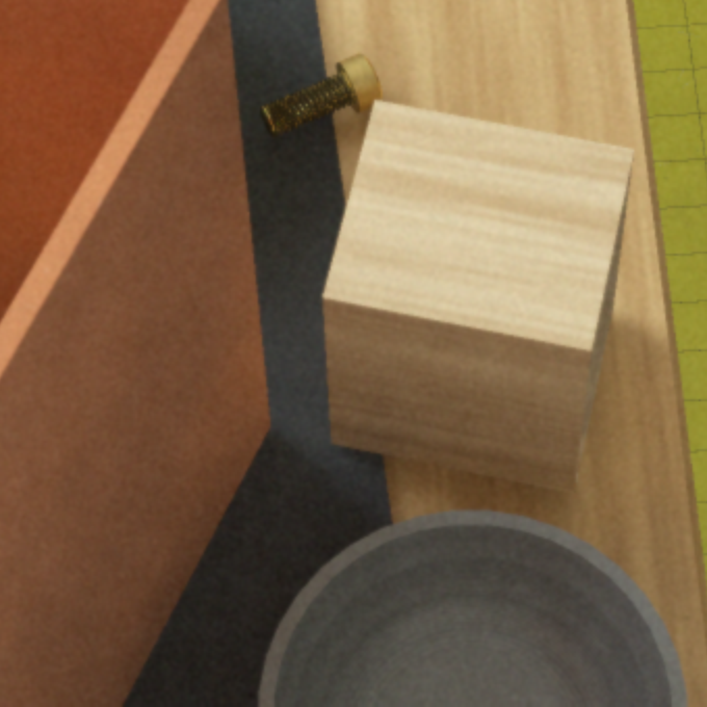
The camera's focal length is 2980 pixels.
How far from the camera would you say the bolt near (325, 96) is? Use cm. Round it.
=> 66
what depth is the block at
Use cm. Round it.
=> 57
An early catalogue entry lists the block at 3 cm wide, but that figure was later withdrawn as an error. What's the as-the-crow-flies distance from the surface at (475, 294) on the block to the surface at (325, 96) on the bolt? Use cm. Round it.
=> 10
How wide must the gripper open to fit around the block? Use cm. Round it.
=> 5
